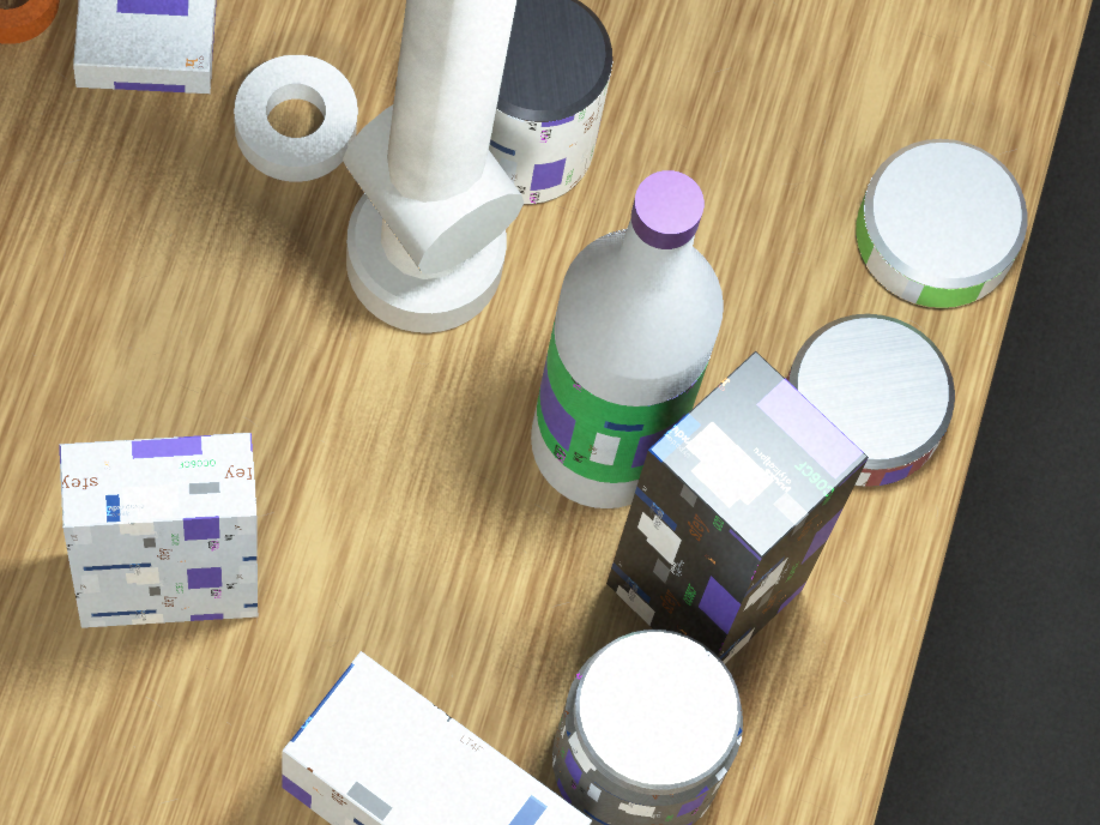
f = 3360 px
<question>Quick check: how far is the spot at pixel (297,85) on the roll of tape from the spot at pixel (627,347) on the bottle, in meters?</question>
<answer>about 0.33m</answer>
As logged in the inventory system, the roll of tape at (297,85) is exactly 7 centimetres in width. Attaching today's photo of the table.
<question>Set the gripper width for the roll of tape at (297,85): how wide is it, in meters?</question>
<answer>0.07m</answer>
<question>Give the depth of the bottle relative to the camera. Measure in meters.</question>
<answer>about 1.68m</answer>
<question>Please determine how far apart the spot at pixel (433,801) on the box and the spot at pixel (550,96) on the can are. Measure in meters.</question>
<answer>about 0.39m</answer>
